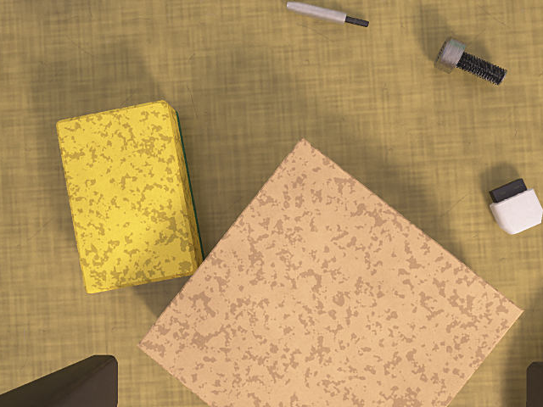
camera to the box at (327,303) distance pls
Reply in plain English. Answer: Measured from the camera, the box at (327,303) is 248 millimetres away.
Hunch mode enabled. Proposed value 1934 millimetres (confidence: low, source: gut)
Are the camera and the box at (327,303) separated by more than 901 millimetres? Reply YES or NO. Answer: NO
